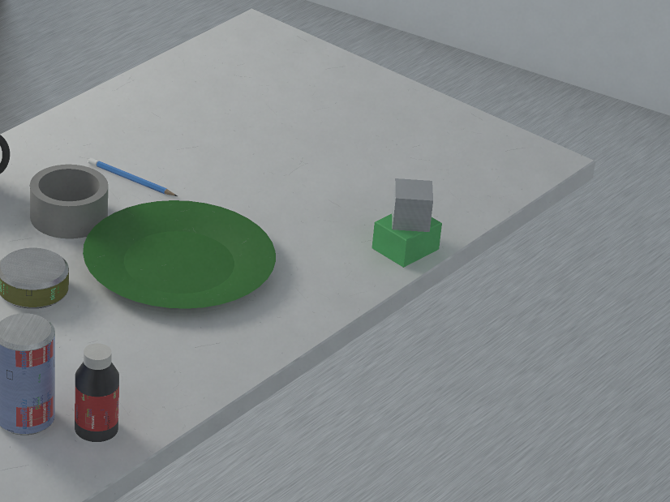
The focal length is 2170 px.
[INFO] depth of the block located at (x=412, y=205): 2.63 meters.
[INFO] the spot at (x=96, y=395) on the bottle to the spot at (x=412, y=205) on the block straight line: 0.53 meters.
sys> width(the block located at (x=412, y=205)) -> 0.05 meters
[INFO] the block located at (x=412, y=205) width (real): 0.05 meters.
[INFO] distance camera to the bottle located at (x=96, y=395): 2.47 meters.
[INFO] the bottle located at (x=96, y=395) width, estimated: 0.05 meters.
